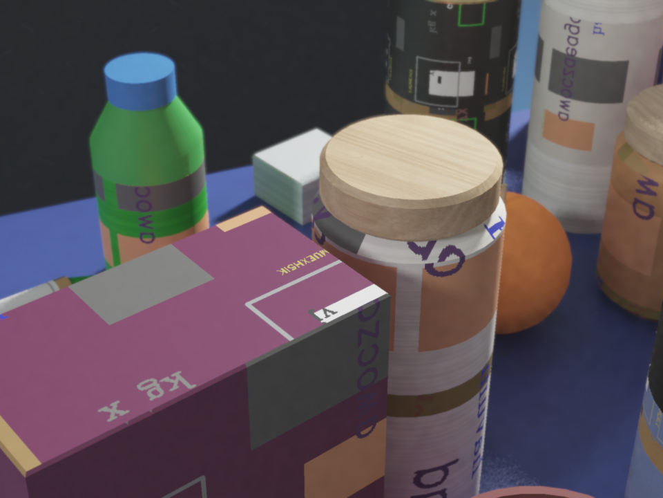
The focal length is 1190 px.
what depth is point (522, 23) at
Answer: Around 303.6 cm
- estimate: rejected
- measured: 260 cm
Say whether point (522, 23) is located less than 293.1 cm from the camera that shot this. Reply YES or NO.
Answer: YES
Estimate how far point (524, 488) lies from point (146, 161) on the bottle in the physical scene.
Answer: Around 20.6 cm
